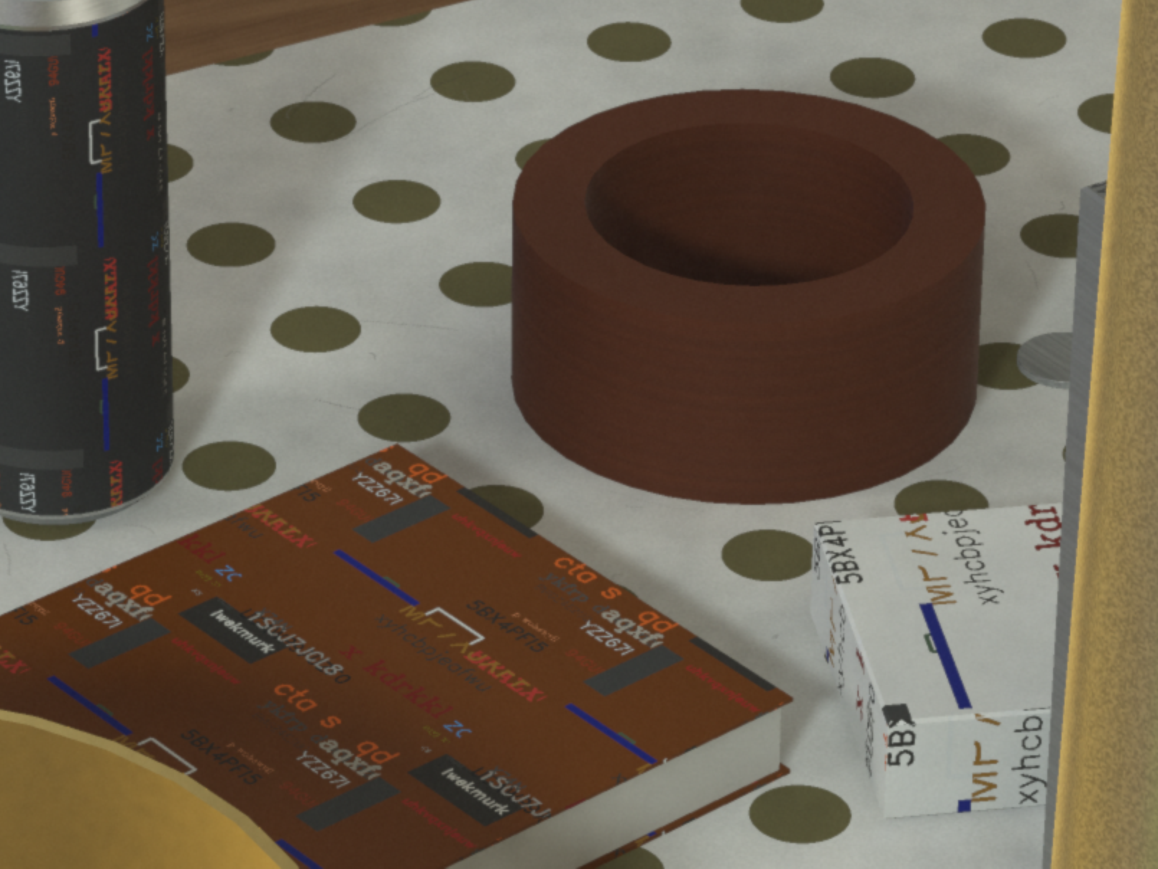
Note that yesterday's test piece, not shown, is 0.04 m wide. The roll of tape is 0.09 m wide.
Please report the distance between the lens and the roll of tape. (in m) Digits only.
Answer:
1.27
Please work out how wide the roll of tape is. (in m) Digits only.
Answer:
0.09
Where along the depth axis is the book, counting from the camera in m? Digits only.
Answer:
1.21
